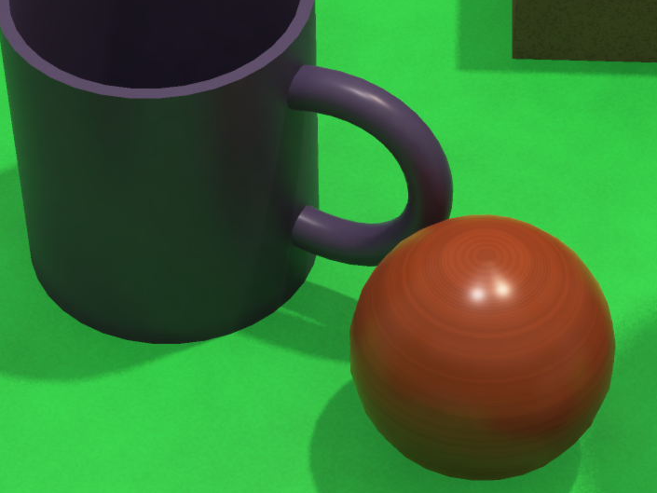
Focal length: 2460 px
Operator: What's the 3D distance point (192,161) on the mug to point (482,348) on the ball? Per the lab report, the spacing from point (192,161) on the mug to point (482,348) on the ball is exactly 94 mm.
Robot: 94 mm, going by the figure you gave.
